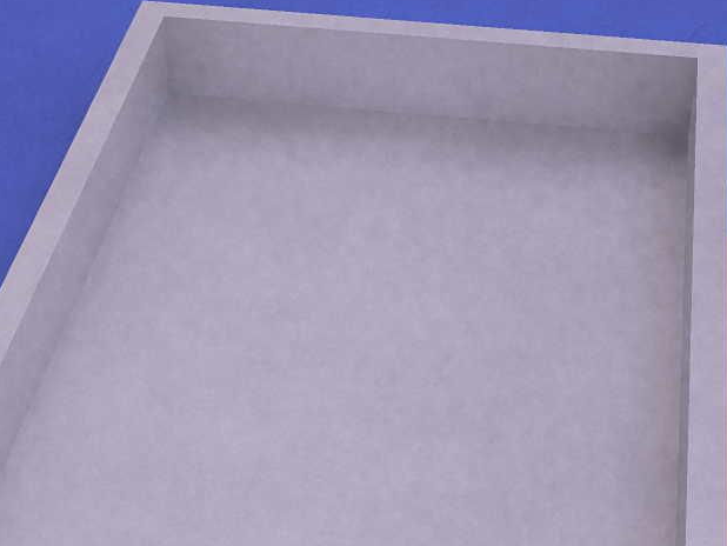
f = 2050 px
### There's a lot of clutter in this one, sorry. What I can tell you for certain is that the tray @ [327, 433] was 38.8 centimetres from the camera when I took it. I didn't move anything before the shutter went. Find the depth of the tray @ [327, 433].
38.8 centimetres

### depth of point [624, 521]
36.9 centimetres

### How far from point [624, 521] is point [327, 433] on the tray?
5.9 centimetres

